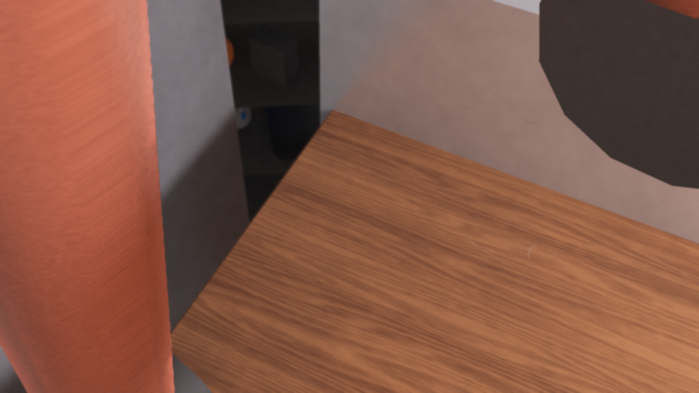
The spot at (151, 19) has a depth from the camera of 53.4 centimeters.
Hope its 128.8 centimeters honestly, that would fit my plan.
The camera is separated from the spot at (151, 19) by 53.4 centimeters.
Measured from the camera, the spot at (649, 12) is 14.4 centimeters away.
